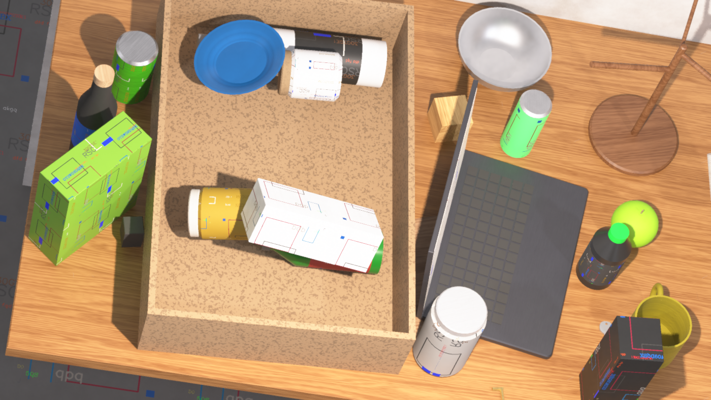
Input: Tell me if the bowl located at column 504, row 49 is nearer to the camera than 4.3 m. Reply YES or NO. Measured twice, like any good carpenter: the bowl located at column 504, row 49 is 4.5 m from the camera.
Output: NO
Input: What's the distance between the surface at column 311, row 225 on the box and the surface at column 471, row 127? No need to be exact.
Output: 0.5 m
